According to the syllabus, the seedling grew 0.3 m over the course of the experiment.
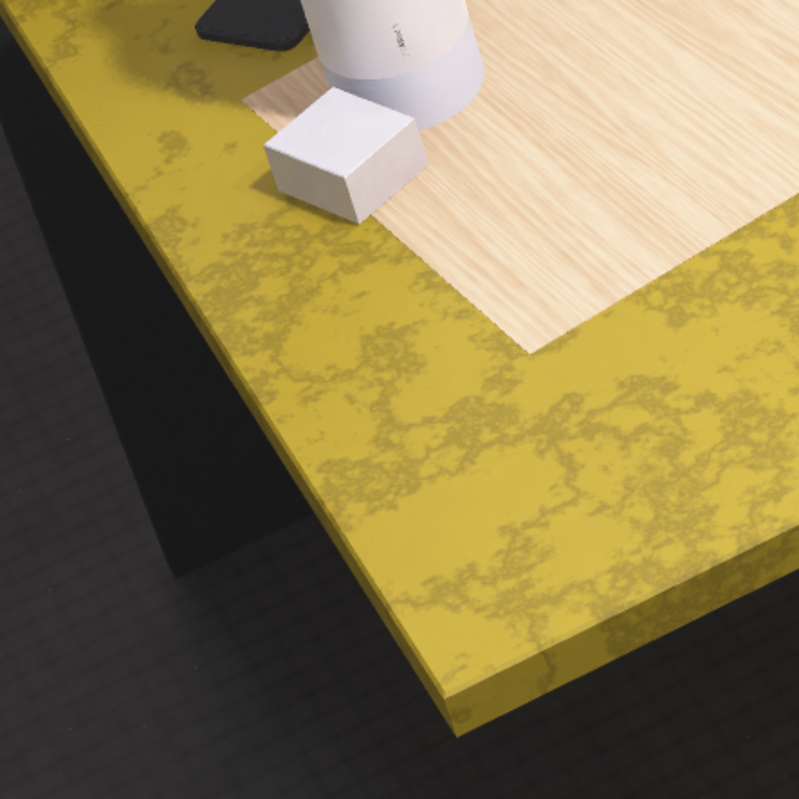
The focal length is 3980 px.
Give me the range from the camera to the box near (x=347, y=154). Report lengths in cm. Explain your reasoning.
Real span ≈ 7.2 cm
Edge pixels: (296, 197), (395, 112)
Apparent span = √((395 - 296)² + (197 - 112)²) = 130 px
Distance = focal length × real span / apparent span = 3980 × 7.2 / 130 = 220.4 cm
